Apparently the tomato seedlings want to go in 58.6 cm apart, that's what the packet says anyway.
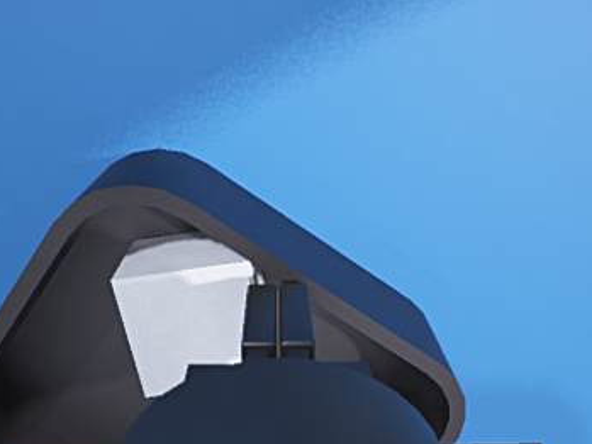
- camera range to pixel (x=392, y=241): 18.2 cm
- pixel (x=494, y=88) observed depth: 16.4 cm
